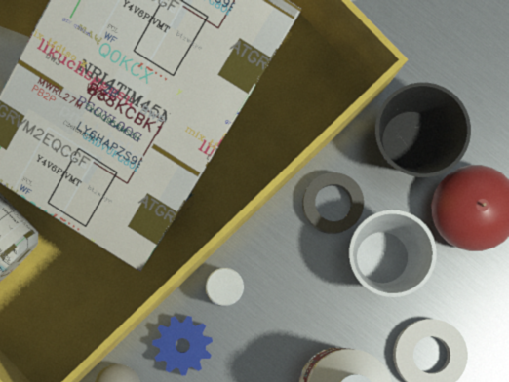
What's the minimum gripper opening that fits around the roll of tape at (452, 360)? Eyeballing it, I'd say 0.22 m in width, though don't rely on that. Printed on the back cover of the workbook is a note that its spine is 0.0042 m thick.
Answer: 0.06 m
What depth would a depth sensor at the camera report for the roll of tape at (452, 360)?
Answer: 1.42 m
